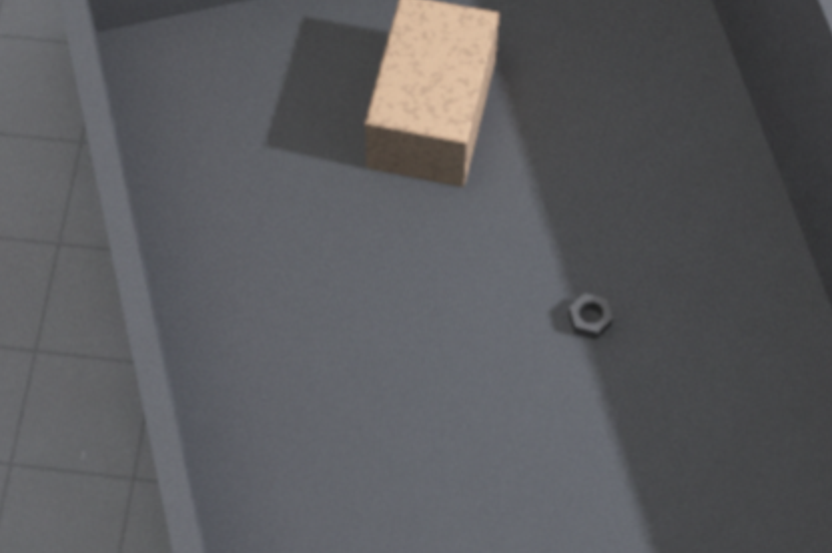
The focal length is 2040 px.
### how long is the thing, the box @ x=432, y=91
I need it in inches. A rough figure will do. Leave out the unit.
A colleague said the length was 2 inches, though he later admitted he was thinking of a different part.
3

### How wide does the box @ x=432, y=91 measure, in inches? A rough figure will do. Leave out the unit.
2

